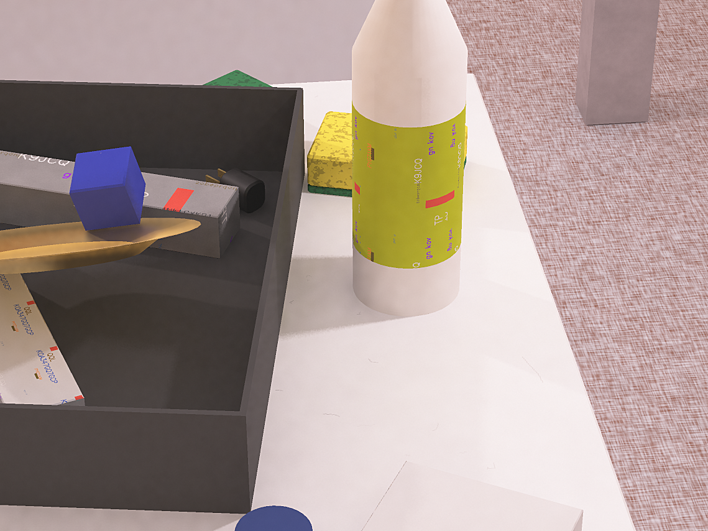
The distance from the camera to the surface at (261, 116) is 1.397 metres.
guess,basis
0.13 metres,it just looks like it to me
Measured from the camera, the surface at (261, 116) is 1.397 metres away.
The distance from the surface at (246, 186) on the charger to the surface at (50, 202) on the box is 0.145 metres.
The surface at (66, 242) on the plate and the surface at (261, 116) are 0.212 metres apart.
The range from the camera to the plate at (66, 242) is 1.26 metres.
